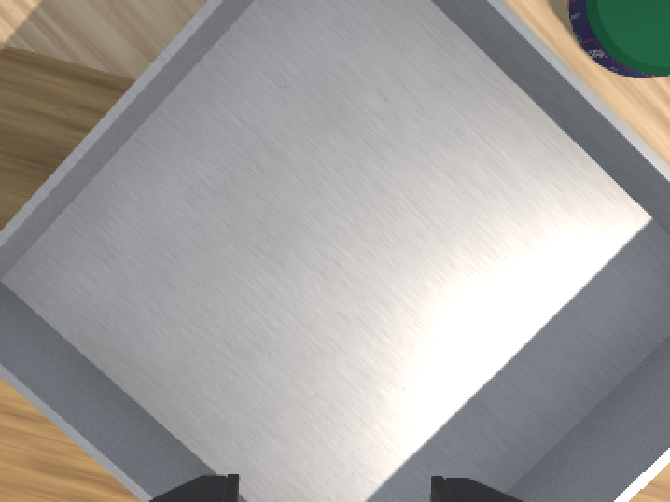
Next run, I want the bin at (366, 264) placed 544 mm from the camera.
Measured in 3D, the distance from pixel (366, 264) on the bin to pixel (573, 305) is 120 mm.
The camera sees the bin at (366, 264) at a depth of 469 mm.
